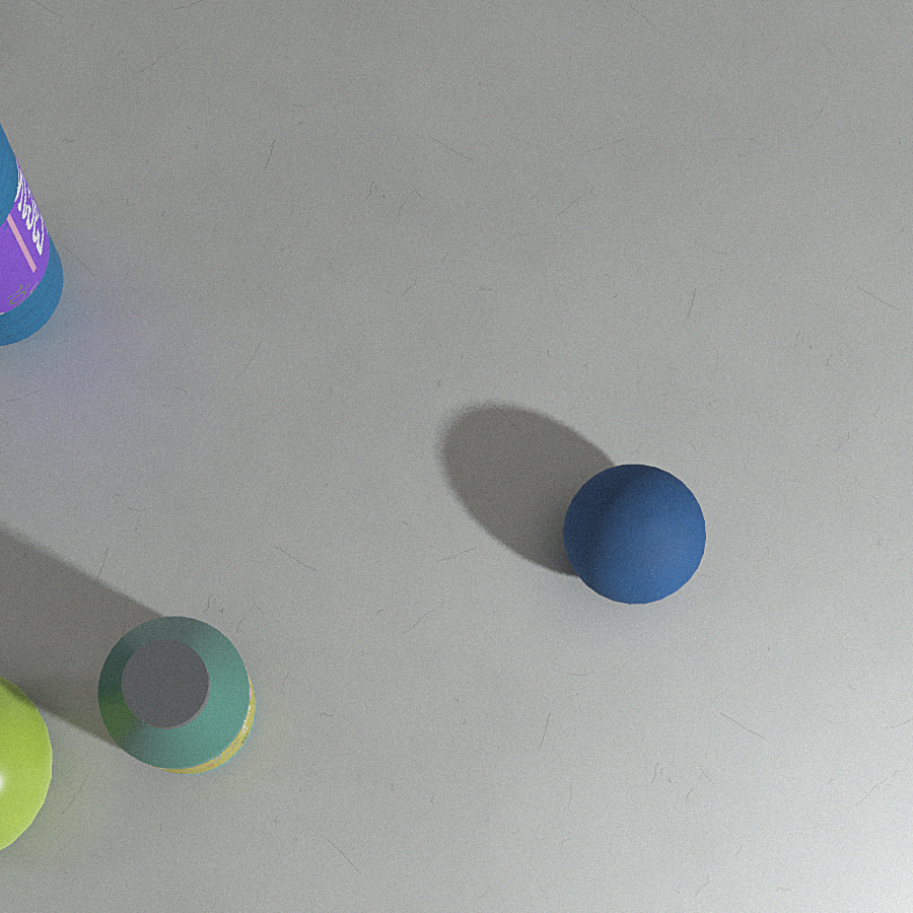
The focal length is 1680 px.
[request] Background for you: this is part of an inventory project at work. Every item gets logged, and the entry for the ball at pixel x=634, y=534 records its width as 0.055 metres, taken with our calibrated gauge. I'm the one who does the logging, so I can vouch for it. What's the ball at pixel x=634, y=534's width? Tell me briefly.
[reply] 0.055 metres wide.
